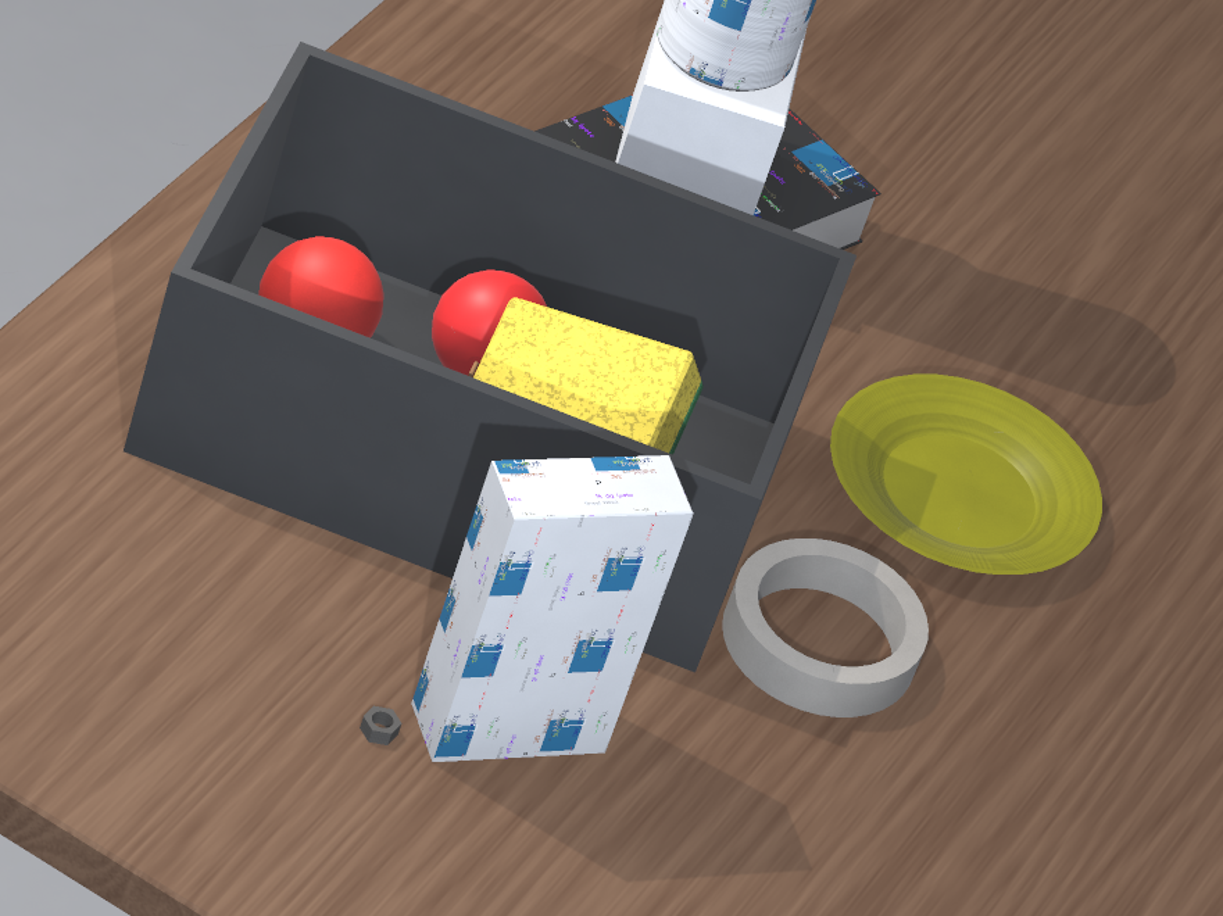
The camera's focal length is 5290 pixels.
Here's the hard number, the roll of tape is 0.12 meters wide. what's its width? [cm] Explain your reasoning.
True span ≈ 12.0 cm (from the question)
No estimate is needed, so the answer is 12.0 cm.
